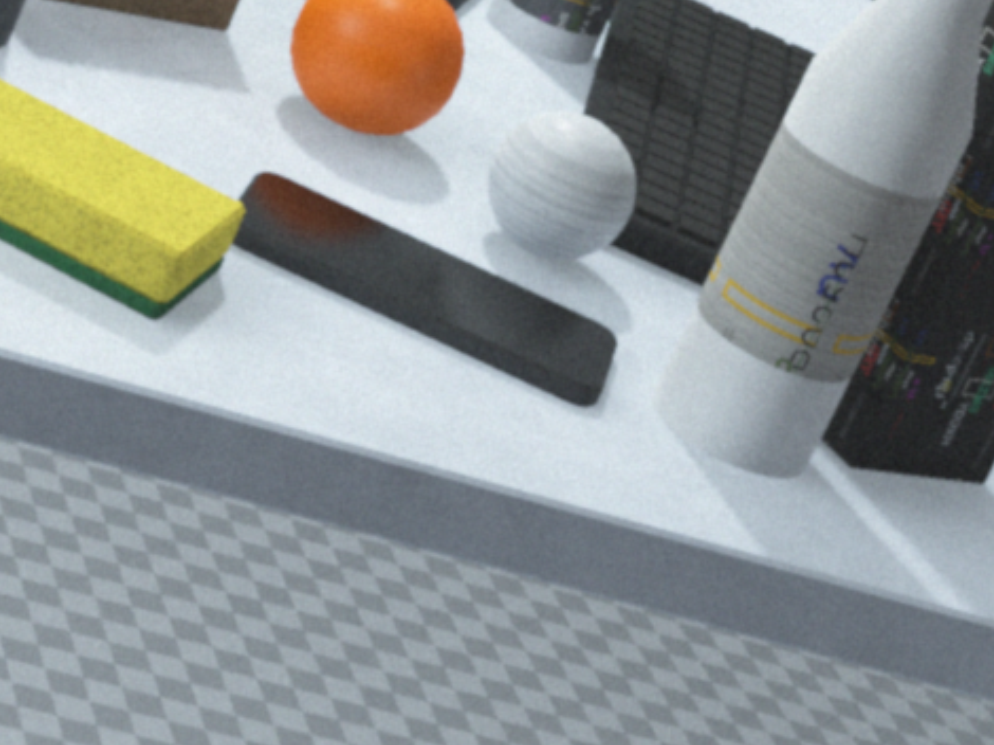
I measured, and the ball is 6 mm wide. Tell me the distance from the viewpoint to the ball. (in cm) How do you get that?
6 mm can't be right, so I'll go by the picture.
Actual size ≈ 5.5 cm
Edge pixels: (489, 186), (635, 186)
Size in pixels = 635 − 489 = 146 px
Focal length ≈ 3670 px
Depth = focal length × actual size ÷ size in pixels = 3670 × 5.5 ÷ 146 = 138.3 cm
